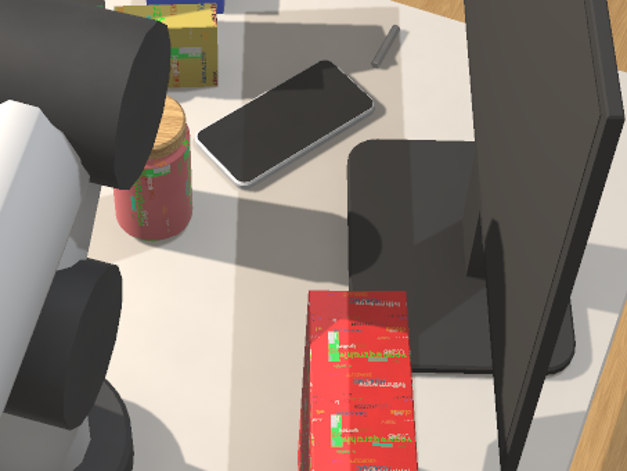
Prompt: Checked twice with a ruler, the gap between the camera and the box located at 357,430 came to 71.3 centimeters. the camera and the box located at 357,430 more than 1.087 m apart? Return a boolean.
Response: false

